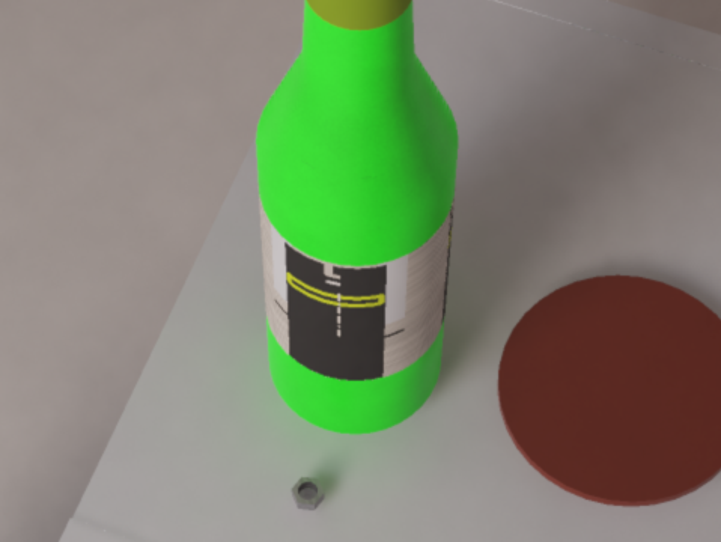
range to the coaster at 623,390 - 31.5 inches.
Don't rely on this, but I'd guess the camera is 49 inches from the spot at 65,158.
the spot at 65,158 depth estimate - 47 inches.
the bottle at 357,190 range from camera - 26.3 inches.
